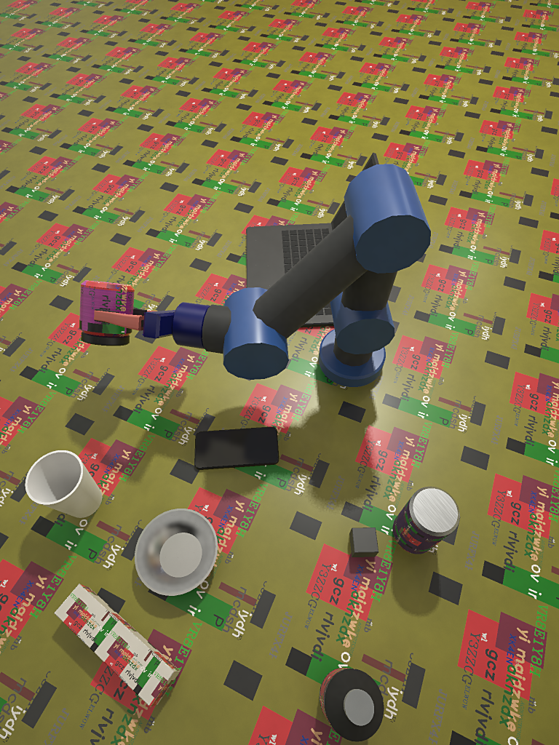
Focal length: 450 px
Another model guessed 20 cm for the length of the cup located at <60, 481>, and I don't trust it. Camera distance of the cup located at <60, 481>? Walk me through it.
Real span ≈ 11.4 cm
Endpoints: (30, 468), (101, 494)
Apparent span = √((101 − 30)² + (494 − 468)²) = 76 px
Depth = focal length × real span ÷ apparent span = 450 × 11.4 ÷ 76 = 67.5 cm
